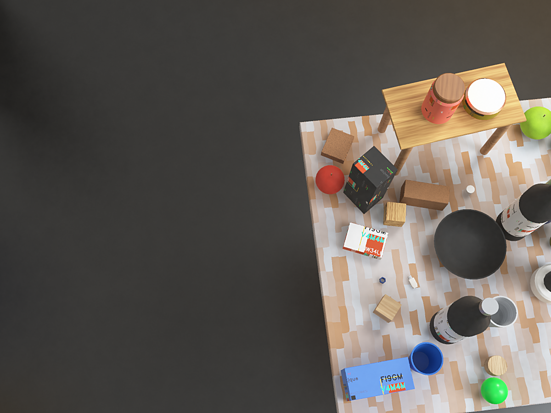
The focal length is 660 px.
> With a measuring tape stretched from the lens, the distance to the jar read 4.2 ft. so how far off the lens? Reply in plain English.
4.2 ft, going by the figure you gave.
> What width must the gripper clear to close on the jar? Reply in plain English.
0.2 ft
